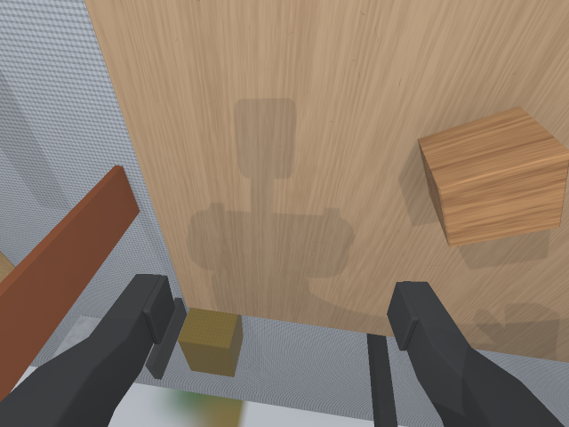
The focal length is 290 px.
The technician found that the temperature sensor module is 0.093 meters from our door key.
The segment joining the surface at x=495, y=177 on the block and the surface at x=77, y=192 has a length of 1.927 meters.
